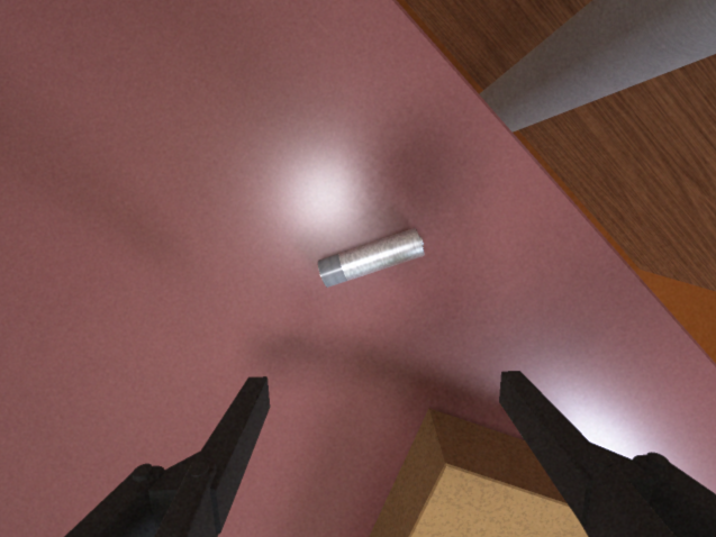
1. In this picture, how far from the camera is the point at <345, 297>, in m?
0.185
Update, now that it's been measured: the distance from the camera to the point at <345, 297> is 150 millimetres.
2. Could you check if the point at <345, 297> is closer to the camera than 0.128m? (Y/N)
N
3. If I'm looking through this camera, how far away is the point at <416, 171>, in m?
0.138
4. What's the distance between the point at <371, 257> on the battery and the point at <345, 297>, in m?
0.025
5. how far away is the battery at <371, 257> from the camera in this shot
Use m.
0.134
